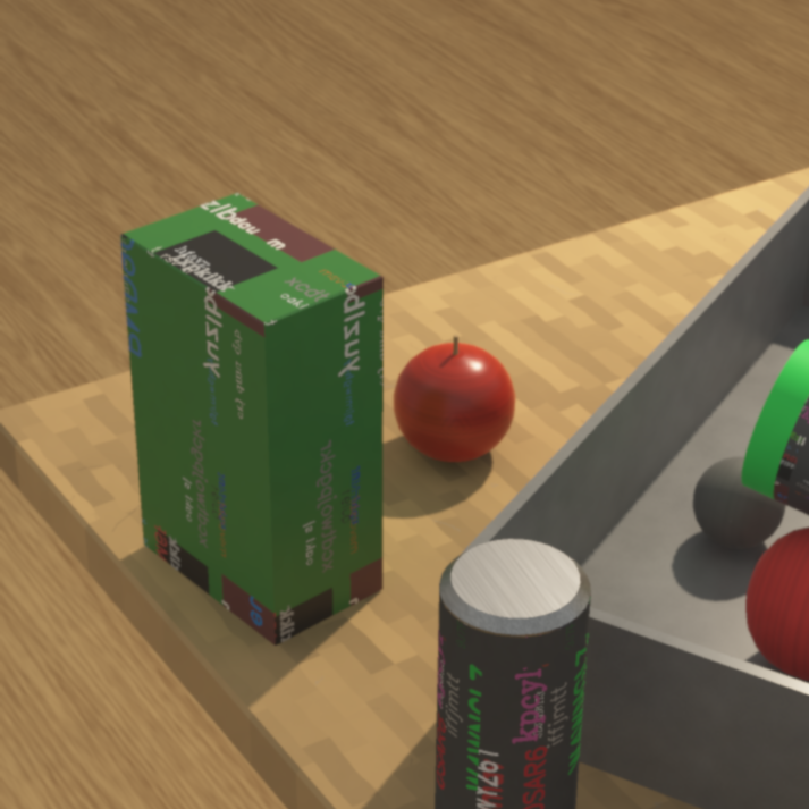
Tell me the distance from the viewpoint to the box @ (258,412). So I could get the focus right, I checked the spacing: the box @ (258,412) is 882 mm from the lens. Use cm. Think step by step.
Depth ≈ 88.2 cm (your figure)
Answer: 88.2 cm
